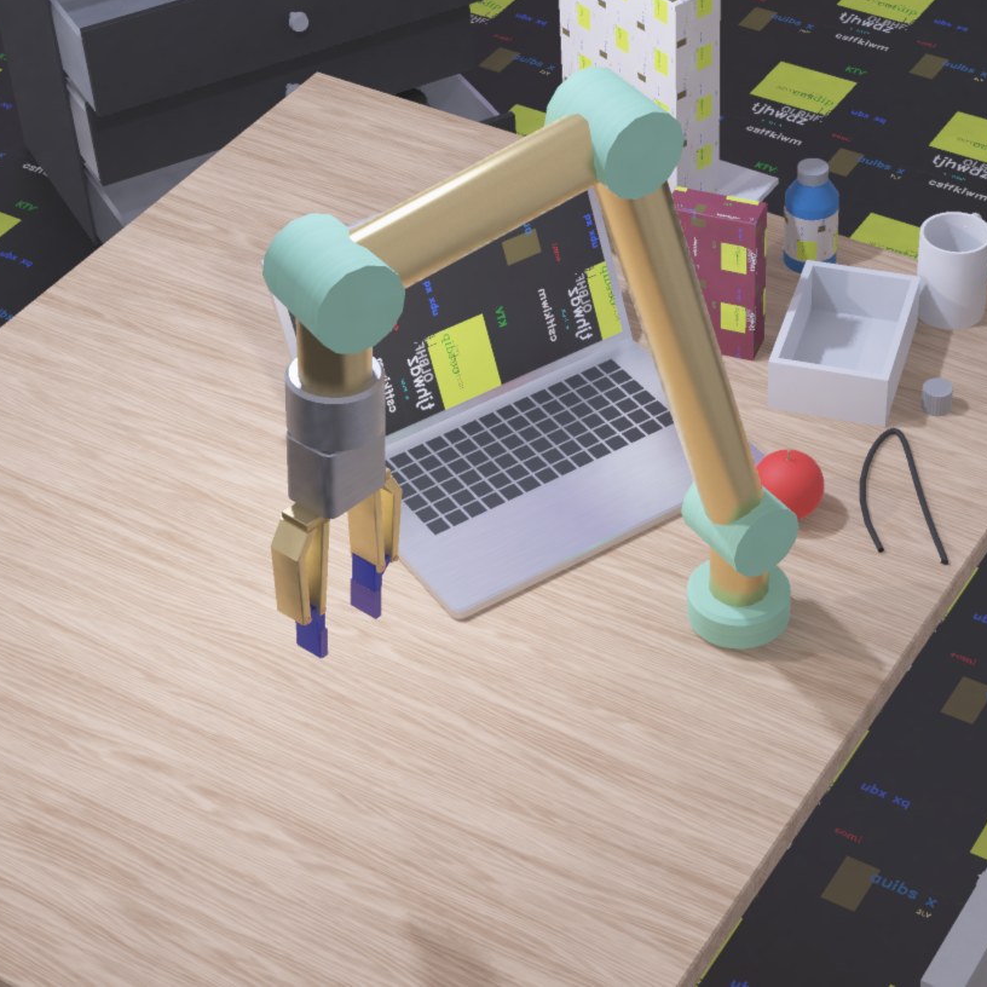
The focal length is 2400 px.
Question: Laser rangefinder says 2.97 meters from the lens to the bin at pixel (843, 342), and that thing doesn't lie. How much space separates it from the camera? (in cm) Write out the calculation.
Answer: Distance: about 297.0 cm (your figure)
So the depth is 297.0 cm.
